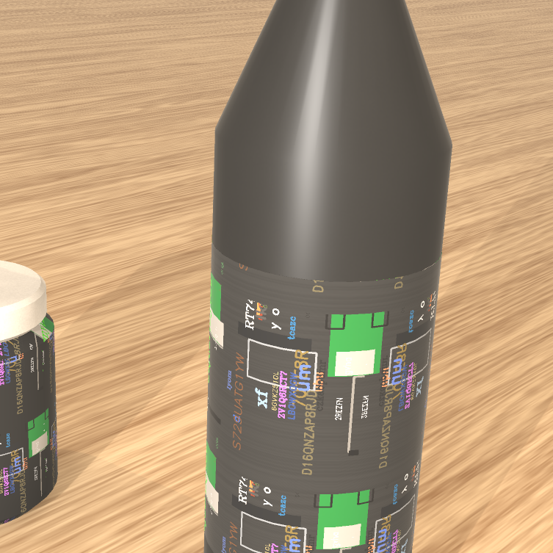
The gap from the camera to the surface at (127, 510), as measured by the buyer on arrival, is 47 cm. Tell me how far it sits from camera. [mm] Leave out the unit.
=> 470
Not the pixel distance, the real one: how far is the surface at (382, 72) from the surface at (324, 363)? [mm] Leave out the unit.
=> 89
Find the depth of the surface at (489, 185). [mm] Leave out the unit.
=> 1003
